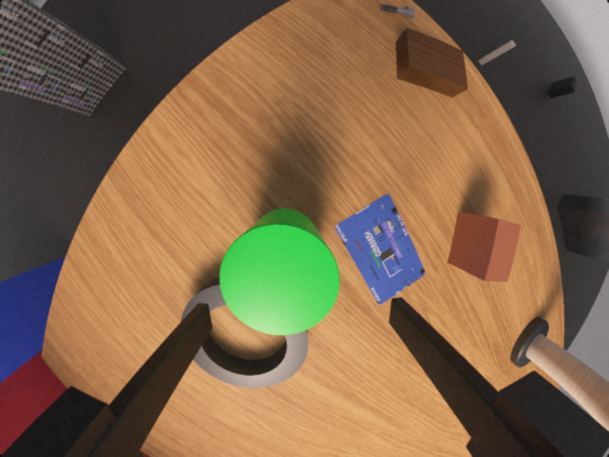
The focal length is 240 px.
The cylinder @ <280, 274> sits 10.1 cm from the camera.
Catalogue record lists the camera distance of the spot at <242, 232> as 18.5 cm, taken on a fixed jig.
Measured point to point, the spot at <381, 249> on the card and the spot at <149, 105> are 142.7 cm apart.
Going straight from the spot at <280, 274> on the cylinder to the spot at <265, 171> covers 10.3 cm.
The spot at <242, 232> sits 18.5 cm from the camera.
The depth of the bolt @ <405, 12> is 14.8 cm.
